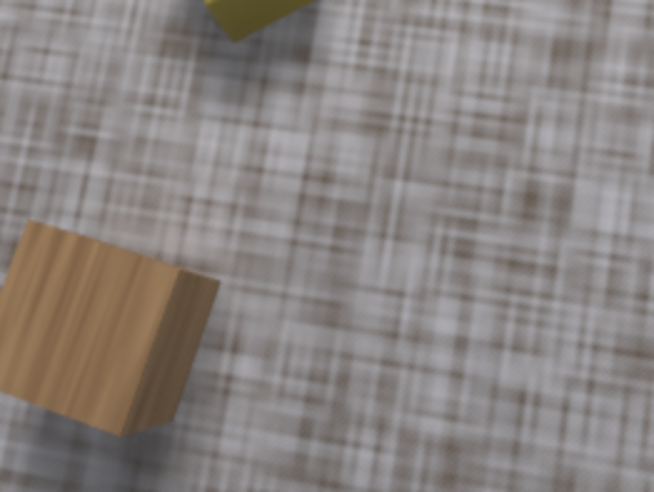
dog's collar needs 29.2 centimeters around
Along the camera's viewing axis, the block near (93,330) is 22.9 centimeters out.
